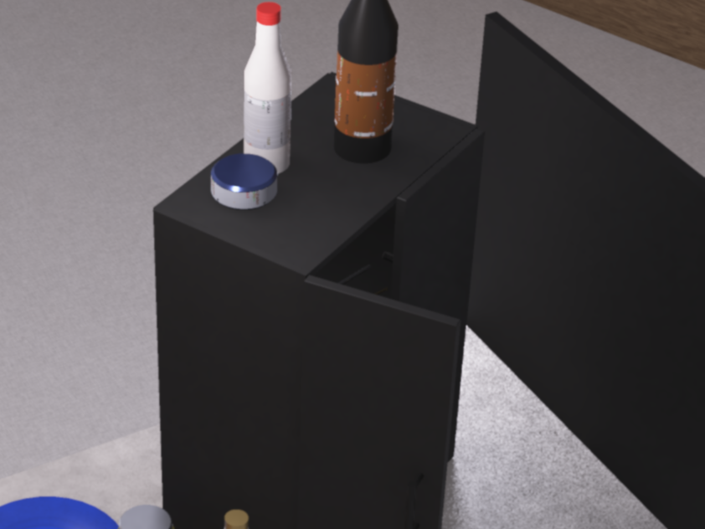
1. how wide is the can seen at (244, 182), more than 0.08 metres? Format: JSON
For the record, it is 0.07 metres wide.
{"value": false}
